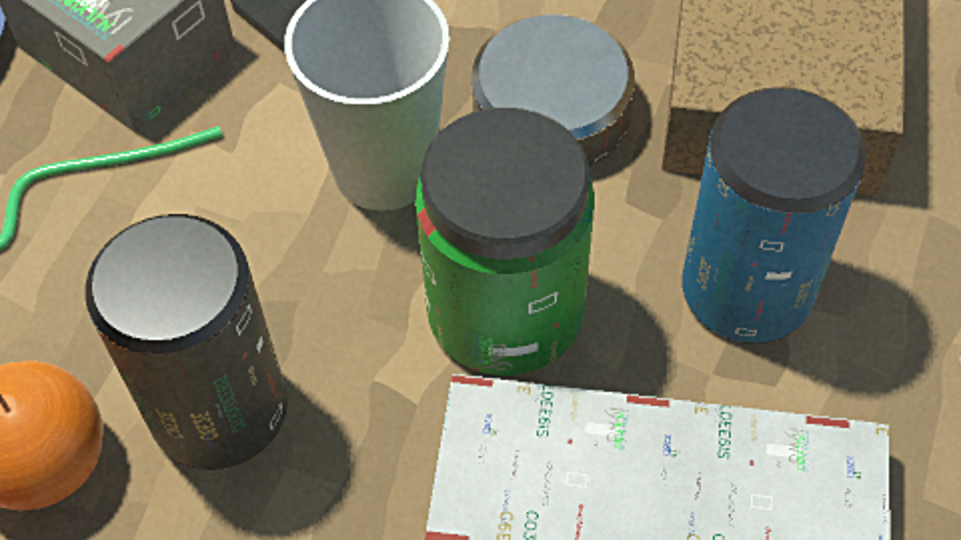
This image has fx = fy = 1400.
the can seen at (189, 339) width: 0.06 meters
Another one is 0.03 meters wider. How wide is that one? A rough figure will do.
0.09 meters.
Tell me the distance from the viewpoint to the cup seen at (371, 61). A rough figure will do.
0.68 meters.
